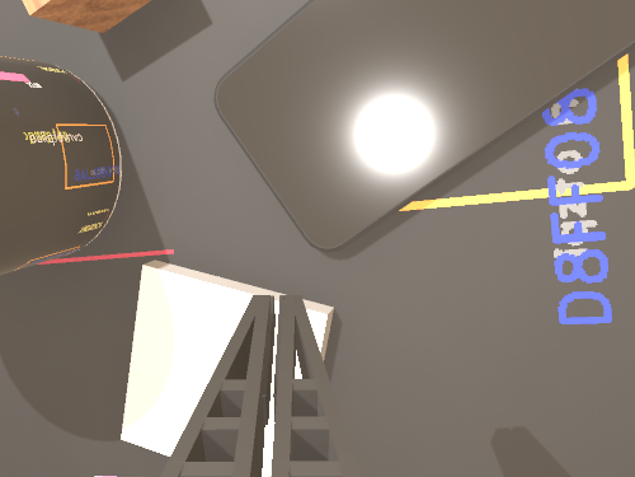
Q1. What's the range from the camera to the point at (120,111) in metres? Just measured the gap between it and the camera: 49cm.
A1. 0.49 m

